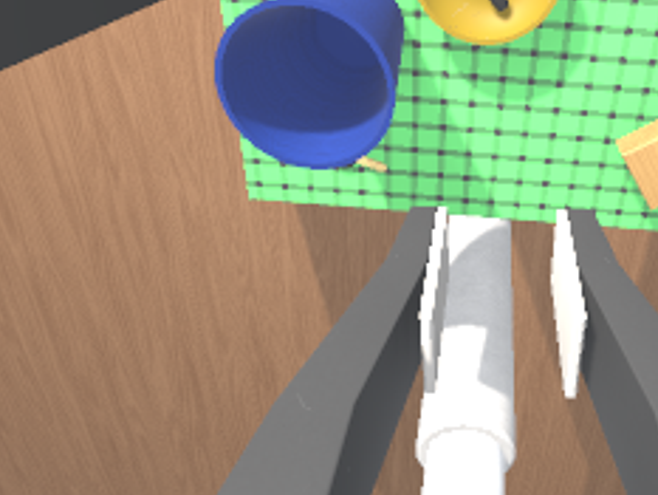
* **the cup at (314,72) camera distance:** 34.3 centimeters
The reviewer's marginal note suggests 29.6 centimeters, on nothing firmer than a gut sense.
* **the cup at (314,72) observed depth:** 34.3 centimeters
